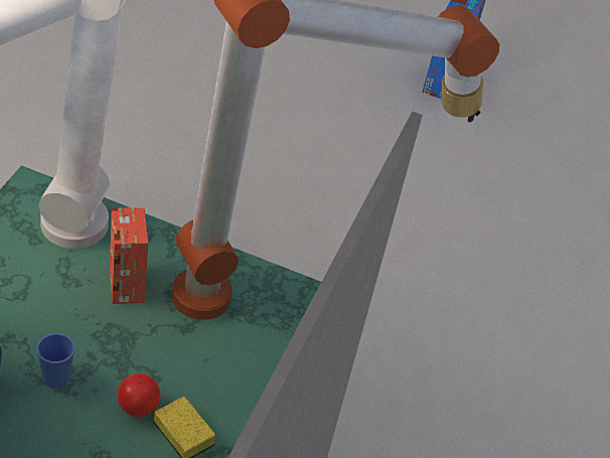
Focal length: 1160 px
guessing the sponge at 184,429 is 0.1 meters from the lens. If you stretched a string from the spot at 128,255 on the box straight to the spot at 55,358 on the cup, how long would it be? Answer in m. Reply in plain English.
Looks like 0.24 meters.
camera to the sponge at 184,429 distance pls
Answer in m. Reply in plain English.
That's 2.09 meters.
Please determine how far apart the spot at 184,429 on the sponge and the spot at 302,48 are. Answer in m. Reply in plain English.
The distance is about 2.2 meters.
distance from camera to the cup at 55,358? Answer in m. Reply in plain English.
It's about 2.17 meters away.
